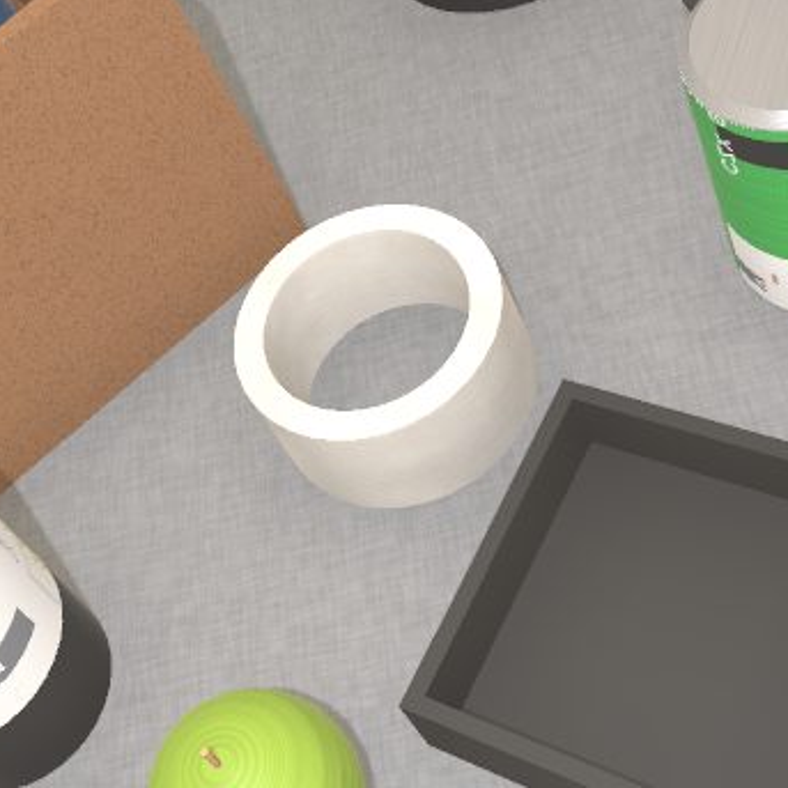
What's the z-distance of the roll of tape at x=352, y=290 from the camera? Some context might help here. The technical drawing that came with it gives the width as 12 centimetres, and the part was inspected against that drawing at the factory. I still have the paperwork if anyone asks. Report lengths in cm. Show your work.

True size = 12.0 cm, as given
Opposite edges: (273, 433), (502, 280)
Size in the image = √((502 - 273)² + (433 - 280)²) = 275 px
Focal length ≈ 1750 px
Depth = focal length × true size / size in the image = 1750 × 12.0 / 275 = 76.4 cm
